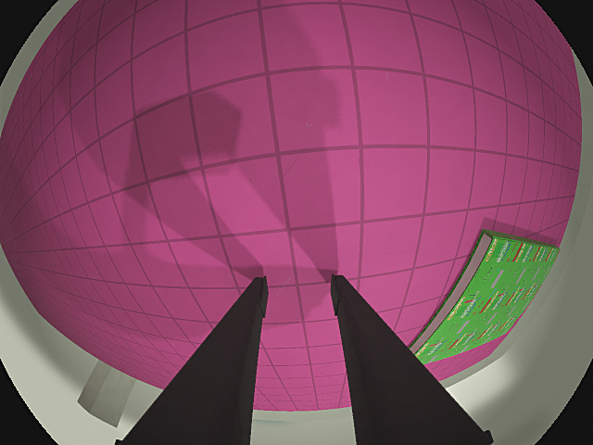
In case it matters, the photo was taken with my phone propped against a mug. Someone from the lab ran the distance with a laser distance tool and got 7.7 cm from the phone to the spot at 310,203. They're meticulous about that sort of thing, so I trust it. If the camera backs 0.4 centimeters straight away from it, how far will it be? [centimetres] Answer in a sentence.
That would be 8.1 centimeters.
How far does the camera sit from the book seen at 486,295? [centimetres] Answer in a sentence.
The distance between the lens and the book seen at 486,295 is 9.2 centimeters.
